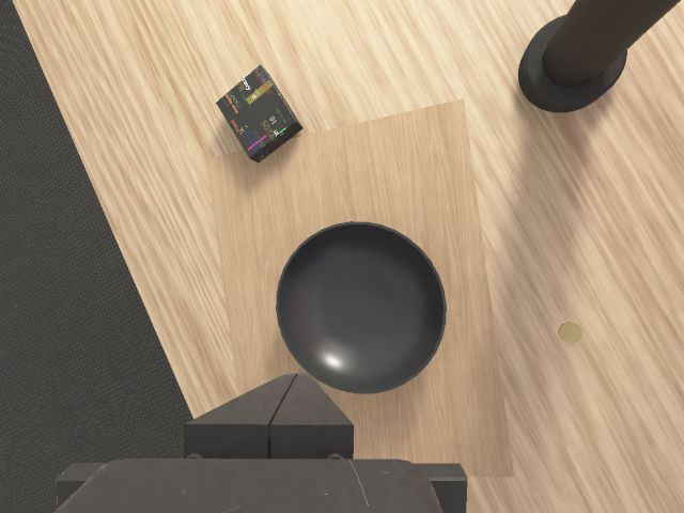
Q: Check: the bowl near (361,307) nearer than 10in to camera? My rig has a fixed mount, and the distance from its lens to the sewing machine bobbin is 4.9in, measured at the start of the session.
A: Nope
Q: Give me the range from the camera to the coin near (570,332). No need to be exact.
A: 13in
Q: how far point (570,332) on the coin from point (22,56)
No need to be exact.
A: 105in
